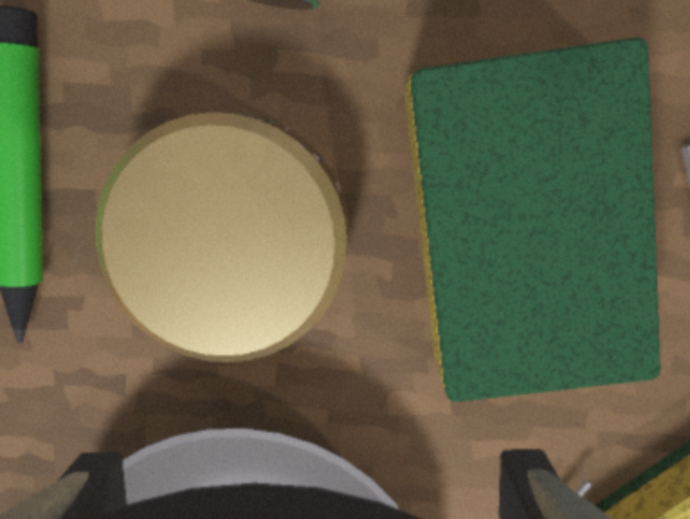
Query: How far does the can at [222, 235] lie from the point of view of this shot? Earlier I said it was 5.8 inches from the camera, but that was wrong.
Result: ~8.4 inches
